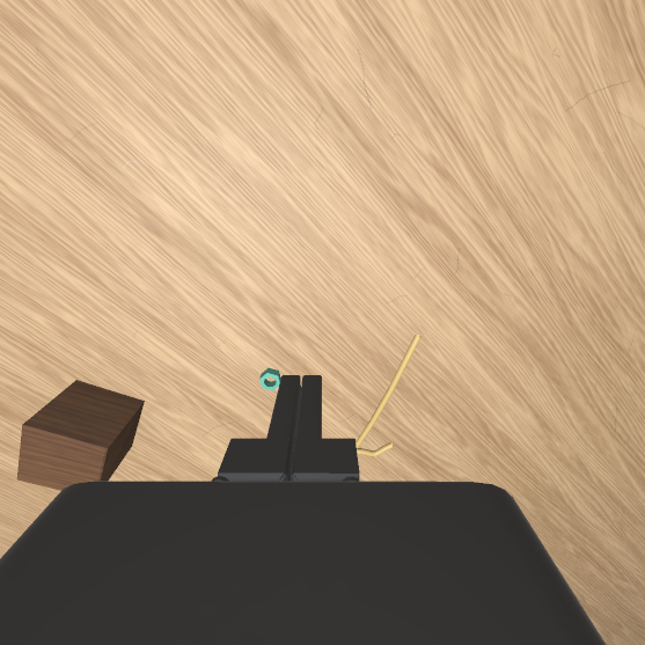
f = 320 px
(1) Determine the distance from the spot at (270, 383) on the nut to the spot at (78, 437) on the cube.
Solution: 0.114 m.
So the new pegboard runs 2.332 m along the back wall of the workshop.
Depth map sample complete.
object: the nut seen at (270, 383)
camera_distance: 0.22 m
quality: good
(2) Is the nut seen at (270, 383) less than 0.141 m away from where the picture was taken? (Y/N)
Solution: N.
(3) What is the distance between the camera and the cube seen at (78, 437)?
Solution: 0.183 m.
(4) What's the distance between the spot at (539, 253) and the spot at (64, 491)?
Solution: 0.241 m.
